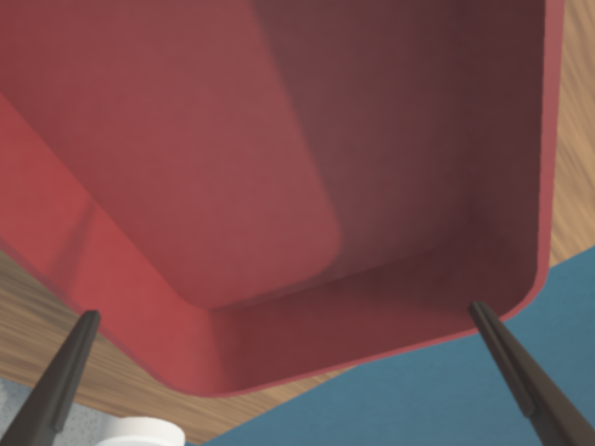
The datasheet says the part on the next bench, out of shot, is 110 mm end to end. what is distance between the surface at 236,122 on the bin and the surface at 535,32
121 mm
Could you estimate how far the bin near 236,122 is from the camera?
185 mm
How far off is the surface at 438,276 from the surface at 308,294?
83 mm
